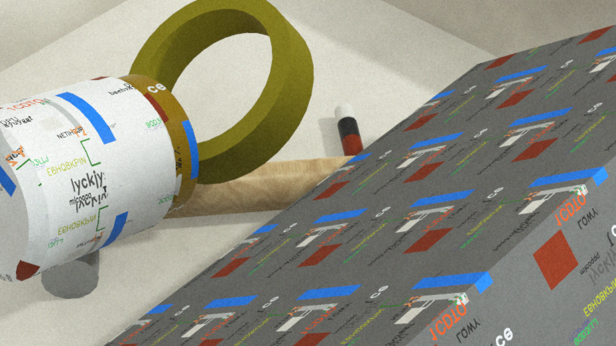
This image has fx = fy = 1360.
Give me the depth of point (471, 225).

0.469 m.

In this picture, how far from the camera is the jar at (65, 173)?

0.575 m.

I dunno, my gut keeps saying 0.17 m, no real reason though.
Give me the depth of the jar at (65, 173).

0.575 m.

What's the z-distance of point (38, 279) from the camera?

0.667 m.

